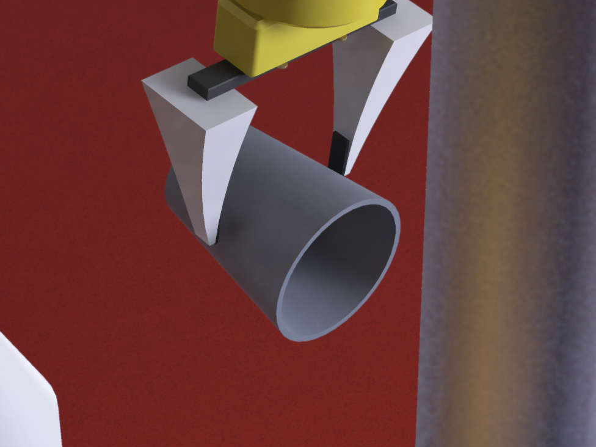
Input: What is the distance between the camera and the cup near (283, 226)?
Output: Roughly 85.4 cm
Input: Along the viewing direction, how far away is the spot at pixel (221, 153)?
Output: Roughly 81.8 cm
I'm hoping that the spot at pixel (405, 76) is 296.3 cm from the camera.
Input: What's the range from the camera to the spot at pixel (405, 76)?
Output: Roughly 318.6 cm
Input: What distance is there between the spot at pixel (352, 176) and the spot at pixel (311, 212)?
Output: Roughly 210.8 cm
